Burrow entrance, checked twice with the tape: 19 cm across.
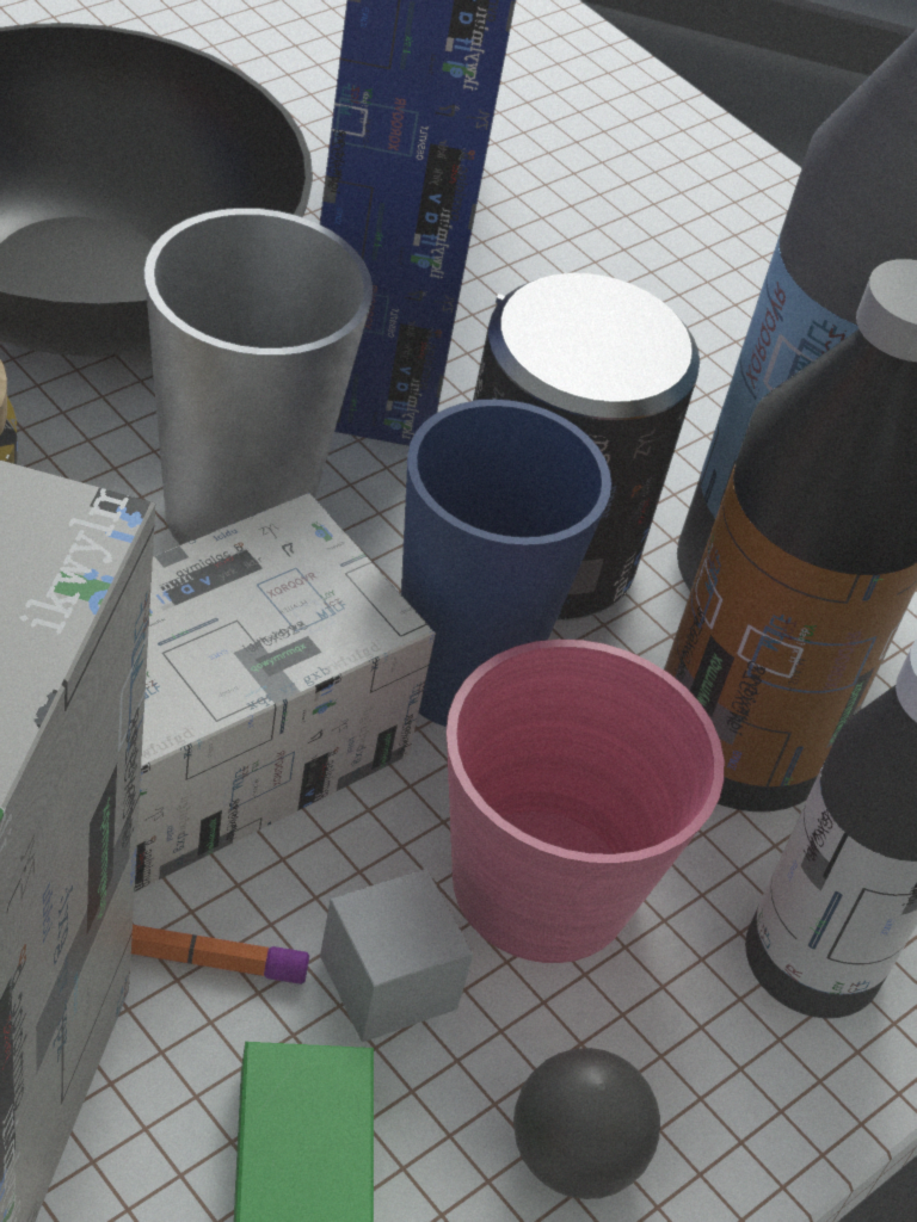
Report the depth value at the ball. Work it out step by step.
Actual size ≈ 4.2 cm
Edges: (514, 1123), (659, 1123)
Size in pixels = 659 − 514 = 145 px
Focal length ≈ 2030 px
Depth = focal length × actual size / size in pixels = 2030 × 4.2 / 145 = 58.8 cm
